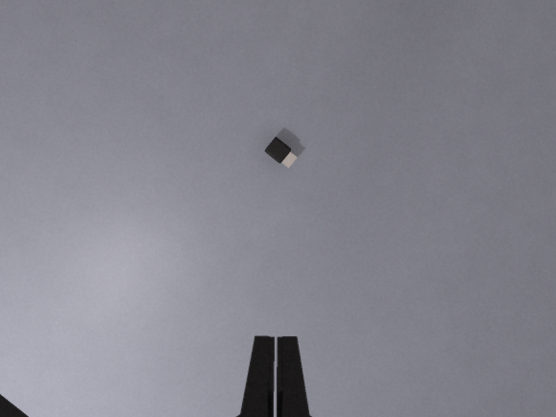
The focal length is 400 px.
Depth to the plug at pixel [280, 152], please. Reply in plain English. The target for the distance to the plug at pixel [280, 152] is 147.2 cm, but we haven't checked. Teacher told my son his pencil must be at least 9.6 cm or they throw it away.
I'd estimate 37.6 cm.
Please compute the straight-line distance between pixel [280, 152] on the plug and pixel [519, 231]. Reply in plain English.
That's roughly 26.1 cm.
